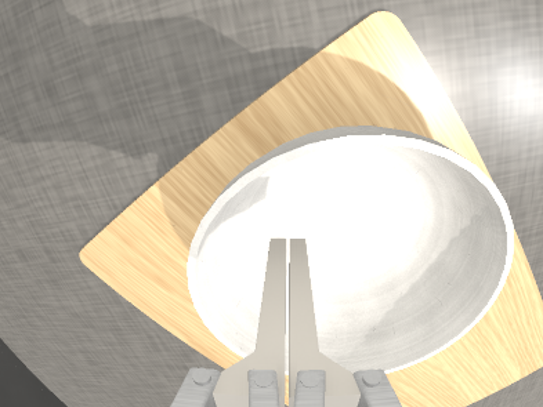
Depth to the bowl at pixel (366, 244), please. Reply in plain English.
The distance from the camera to the bowl at pixel (366, 244) is 19.5 centimetres.
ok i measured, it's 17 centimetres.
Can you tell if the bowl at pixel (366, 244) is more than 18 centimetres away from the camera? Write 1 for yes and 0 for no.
0
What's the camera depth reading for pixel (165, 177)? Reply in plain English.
The distance between the lens and pixel (165, 177) is 16 centimetres.
